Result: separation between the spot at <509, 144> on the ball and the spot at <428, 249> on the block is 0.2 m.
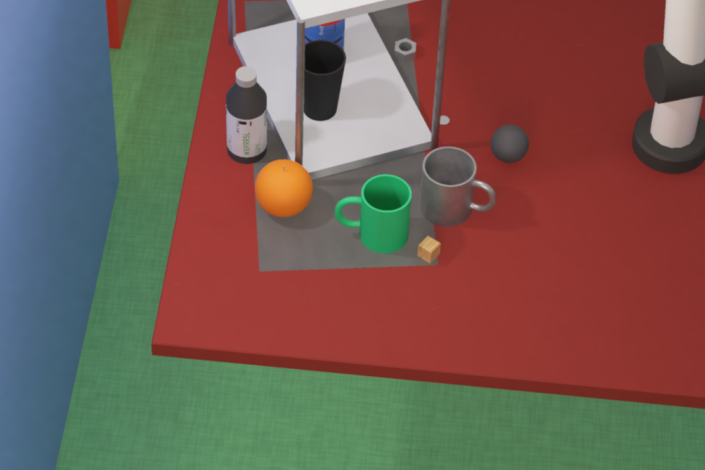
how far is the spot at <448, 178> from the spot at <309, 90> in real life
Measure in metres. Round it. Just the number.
0.2
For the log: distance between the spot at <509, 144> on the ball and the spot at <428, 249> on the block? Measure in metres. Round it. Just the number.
0.2
